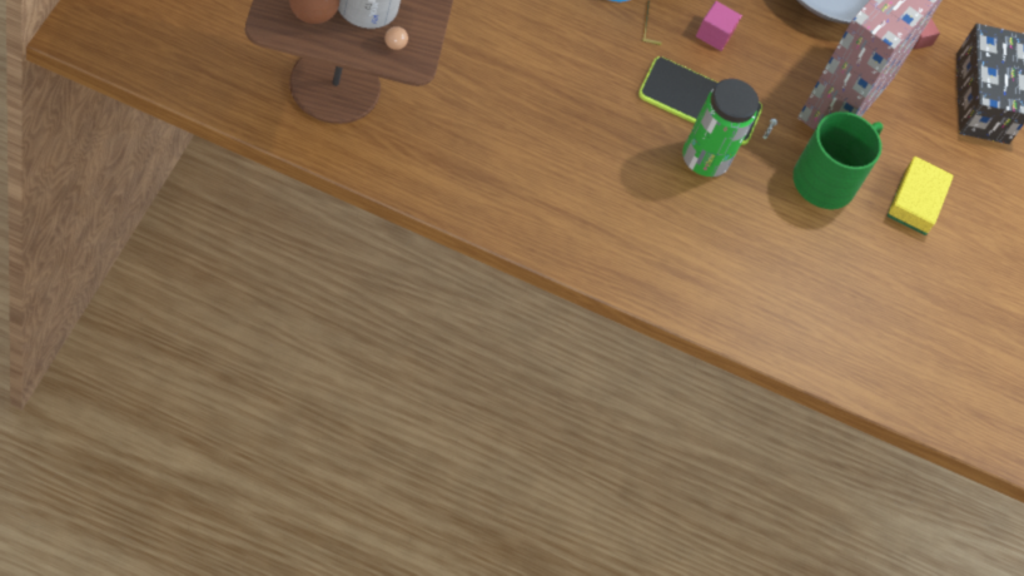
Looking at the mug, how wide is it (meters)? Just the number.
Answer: 0.08
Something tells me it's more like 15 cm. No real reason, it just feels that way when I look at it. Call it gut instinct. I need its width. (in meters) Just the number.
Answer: 0.08
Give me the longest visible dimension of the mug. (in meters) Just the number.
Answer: 0.12
